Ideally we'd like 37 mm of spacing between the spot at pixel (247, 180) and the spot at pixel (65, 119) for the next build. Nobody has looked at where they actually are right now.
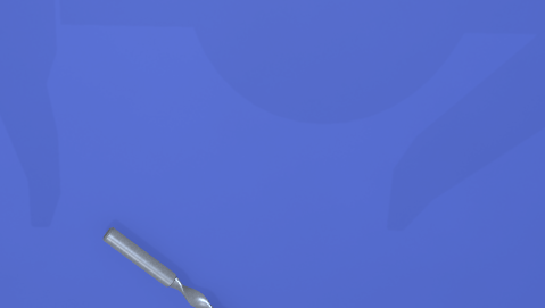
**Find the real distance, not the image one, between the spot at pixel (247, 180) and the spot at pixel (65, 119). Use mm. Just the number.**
57

